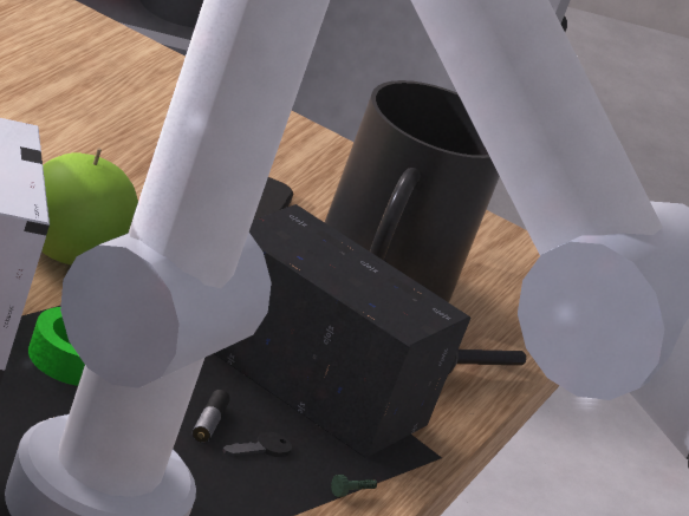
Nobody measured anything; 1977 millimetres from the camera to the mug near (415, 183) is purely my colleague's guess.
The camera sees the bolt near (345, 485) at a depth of 1456 millimetres.
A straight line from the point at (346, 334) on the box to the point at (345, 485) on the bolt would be 88 millimetres long.
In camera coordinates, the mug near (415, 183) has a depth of 1605 millimetres.
